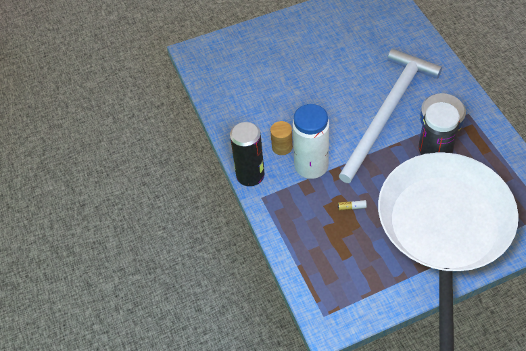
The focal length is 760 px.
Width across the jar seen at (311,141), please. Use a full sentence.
The true width of the jar seen at (311,141) is 0.06 m.
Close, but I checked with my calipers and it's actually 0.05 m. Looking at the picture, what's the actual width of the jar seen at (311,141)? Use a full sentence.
Width-wise, the jar seen at (311,141) comes in at 0.05 m.
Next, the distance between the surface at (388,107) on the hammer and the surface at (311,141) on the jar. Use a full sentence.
Between the surface at (388,107) on the hammer and the surface at (311,141) on the jar, the distance is 0.19 m.
